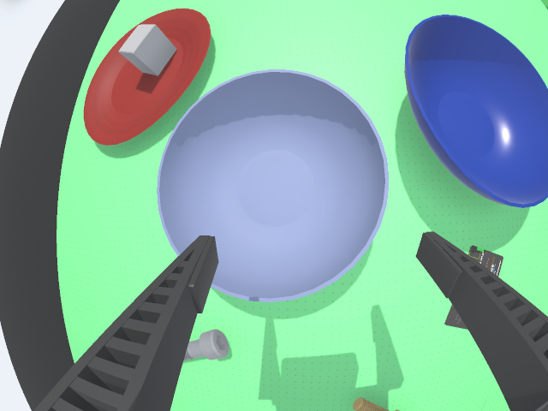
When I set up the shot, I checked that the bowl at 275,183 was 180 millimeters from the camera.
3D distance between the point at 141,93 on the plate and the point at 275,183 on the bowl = 188 millimeters.
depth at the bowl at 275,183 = 180 millimeters.
